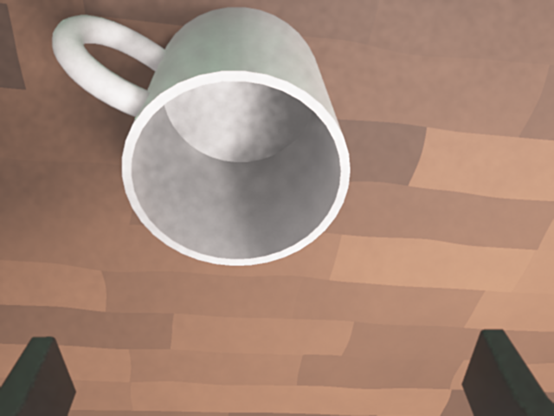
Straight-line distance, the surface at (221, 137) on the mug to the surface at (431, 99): 10.8 centimeters.
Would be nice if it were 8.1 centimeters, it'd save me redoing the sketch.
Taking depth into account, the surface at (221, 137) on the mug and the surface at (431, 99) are 10.8 centimeters apart.
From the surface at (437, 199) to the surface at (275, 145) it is 10.3 centimeters.
